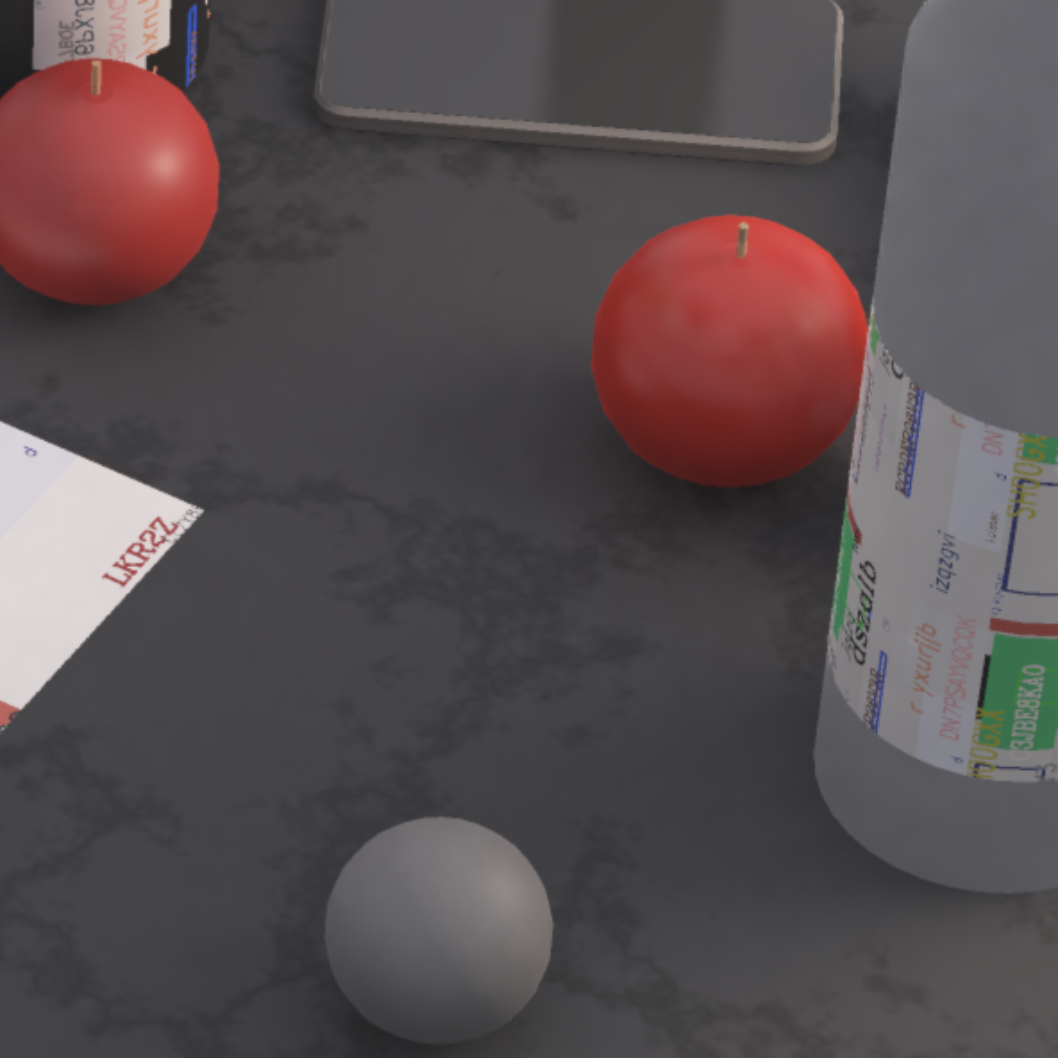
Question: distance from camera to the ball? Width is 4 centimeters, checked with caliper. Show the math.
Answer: Real size = 4.0 cm, as given
Edge pixels: (339, 881), (539, 981)
Size in the image = √((539 − 339)² + (981 − 881)²) = 224 px
Focal length ≈ 6590 px
Distance = focal length × real size / size in the image = 6590 × 4.0 / 224 = 117.7 cm
